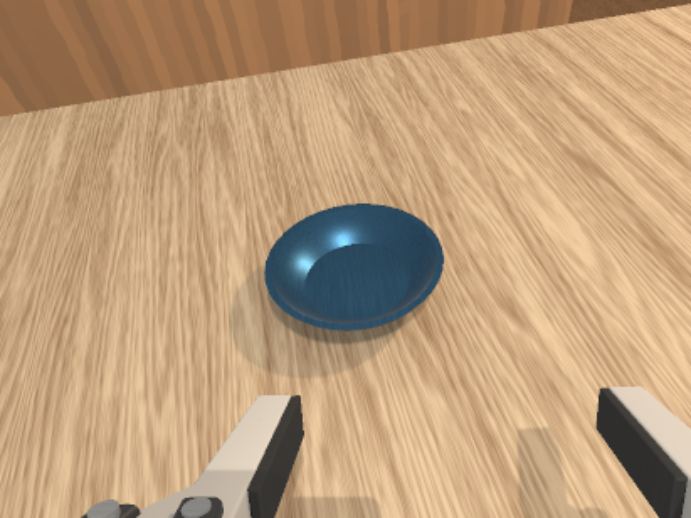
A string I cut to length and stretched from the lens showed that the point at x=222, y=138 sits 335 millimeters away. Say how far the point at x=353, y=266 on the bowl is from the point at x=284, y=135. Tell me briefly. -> Straight line: 133 millimeters.
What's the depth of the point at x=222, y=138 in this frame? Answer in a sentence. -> The answer is 335 millimeters.
